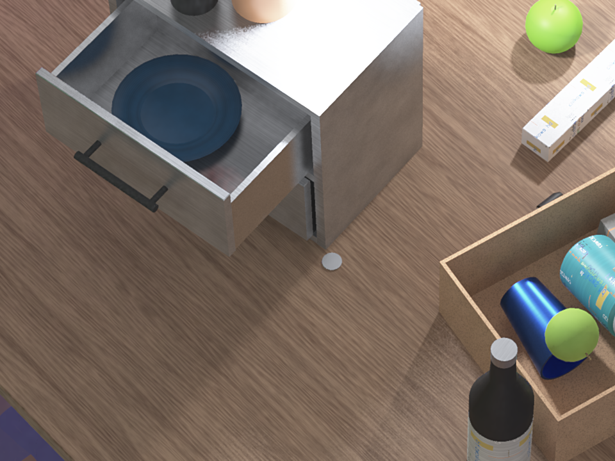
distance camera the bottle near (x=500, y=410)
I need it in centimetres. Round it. Somewhere near 348 centimetres.
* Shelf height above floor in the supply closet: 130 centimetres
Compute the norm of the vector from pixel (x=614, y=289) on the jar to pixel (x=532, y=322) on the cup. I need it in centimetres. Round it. Looks like 11 centimetres.
